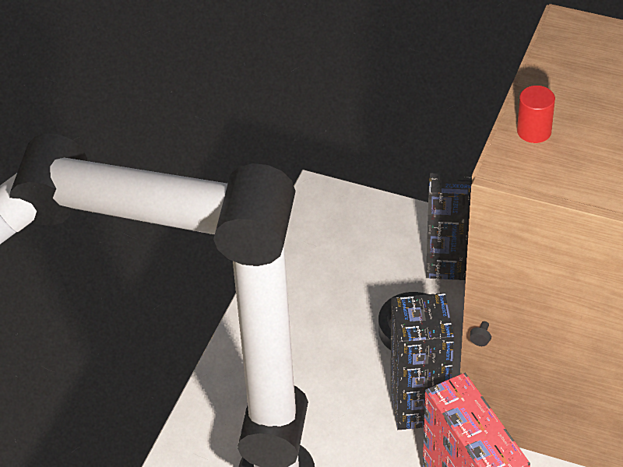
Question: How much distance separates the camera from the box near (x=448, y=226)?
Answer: 2.48 m

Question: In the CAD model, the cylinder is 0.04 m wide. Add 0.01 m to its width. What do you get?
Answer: 0.05 m

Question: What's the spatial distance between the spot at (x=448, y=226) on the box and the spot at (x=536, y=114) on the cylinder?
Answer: 0.48 m

